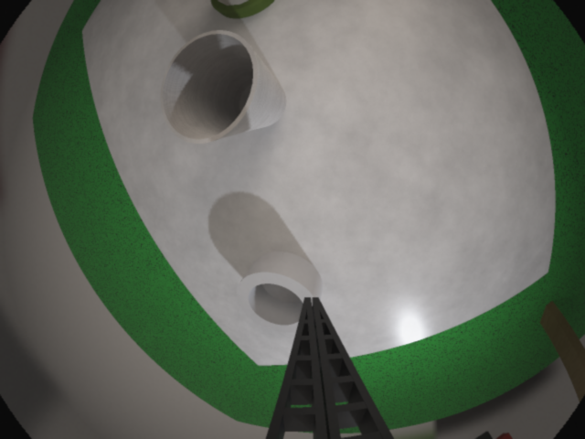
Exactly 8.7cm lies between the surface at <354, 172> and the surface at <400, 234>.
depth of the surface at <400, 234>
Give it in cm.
21.3cm

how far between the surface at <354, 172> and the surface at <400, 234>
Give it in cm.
8.7cm

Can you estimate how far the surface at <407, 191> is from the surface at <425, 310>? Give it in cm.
18.1cm

